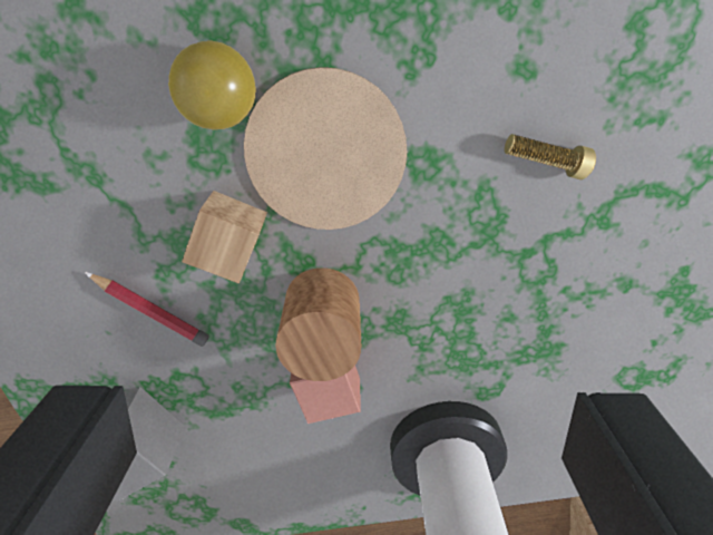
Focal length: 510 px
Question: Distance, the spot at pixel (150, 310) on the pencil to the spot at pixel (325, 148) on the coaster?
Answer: 15.9 cm

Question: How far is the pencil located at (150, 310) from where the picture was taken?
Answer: 33.8 cm

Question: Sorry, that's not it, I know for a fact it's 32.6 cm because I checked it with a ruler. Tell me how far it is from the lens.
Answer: 32.6 cm

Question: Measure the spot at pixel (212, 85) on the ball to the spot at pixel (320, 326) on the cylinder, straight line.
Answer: 13.3 cm

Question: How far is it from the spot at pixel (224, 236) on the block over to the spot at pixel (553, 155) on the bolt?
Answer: 18.4 cm

